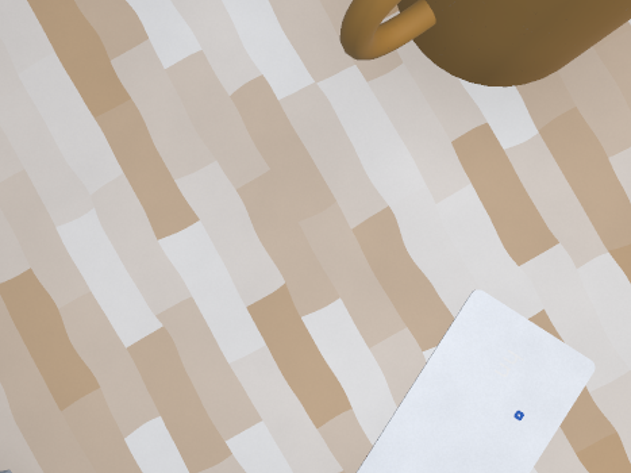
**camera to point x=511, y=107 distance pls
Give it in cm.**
22.8 centimeters

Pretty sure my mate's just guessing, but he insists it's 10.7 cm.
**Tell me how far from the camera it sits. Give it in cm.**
22.8 centimeters

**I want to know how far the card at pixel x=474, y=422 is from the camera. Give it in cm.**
22.1 centimeters

